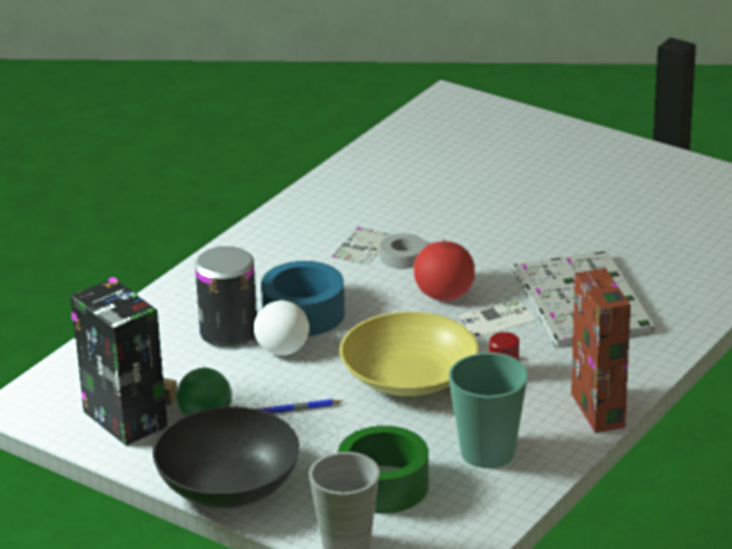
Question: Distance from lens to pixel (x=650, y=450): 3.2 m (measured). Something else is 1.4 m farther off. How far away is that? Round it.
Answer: 4.6 m

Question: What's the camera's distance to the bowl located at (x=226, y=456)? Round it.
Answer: roughly 2 m

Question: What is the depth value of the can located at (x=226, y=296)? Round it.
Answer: roughly 2.1 m

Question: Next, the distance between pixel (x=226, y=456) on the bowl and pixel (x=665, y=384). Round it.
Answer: roughly 0.4 m

